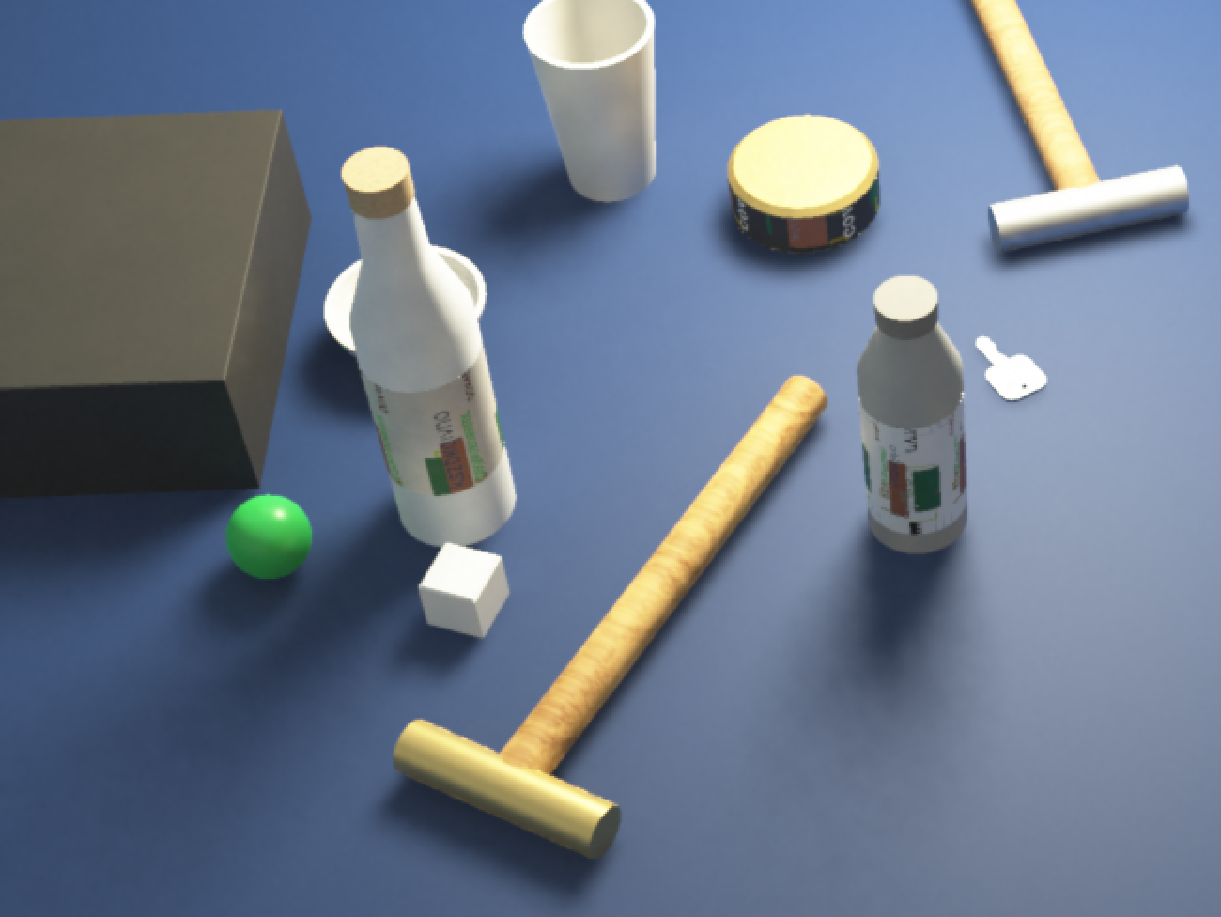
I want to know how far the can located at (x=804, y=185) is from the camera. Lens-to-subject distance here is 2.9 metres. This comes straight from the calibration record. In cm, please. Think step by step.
Depth ≈ 290.0 cm (from the question)
So the depth is 290.0 cm.
